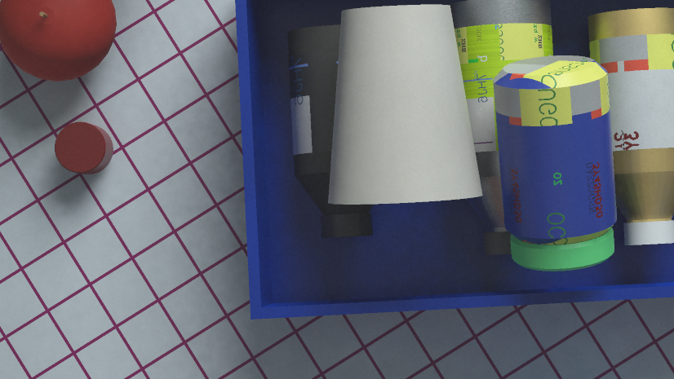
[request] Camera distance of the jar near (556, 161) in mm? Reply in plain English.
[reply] The jar near (556, 161) has a depth from the camera of 1001 millimetres.
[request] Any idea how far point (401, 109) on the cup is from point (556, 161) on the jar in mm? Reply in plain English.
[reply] Measured in 3D, the distance from point (401, 109) on the cup to point (556, 161) on the jar is 87 millimetres.
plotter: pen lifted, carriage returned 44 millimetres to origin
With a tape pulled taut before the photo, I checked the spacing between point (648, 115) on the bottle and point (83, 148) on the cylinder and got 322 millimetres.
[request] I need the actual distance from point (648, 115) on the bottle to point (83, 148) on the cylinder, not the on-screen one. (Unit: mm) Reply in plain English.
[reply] The distance from point (648, 115) on the bottle to point (83, 148) on the cylinder is 322 millimetres.
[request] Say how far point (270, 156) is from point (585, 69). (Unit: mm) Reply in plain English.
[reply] A string stretched from point (270, 156) to point (585, 69) would measure 216 millimetres.
